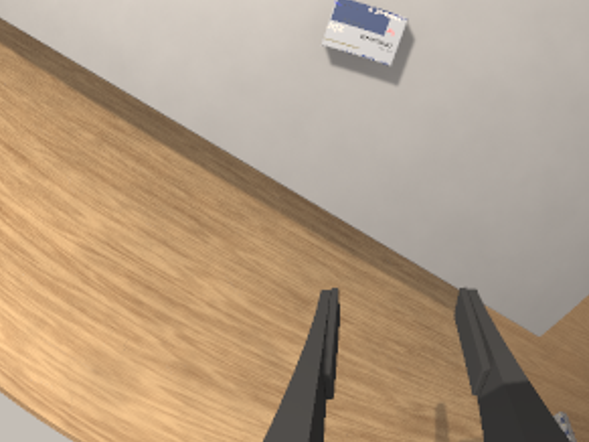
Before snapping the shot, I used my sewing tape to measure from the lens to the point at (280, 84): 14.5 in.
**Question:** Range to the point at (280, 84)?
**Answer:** 14.5 in

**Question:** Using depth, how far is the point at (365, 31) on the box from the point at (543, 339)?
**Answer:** ~74.2 in

